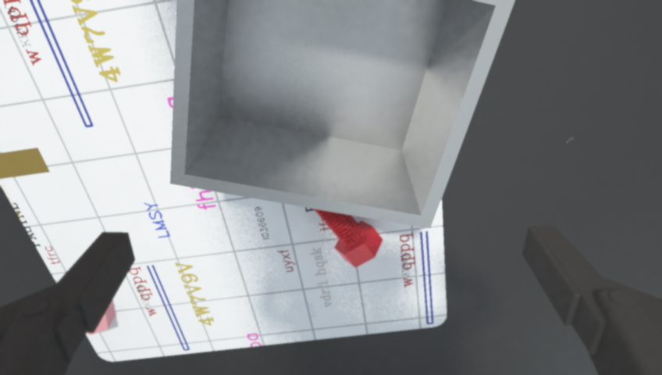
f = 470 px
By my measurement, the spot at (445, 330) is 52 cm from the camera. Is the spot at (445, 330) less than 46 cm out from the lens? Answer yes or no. no
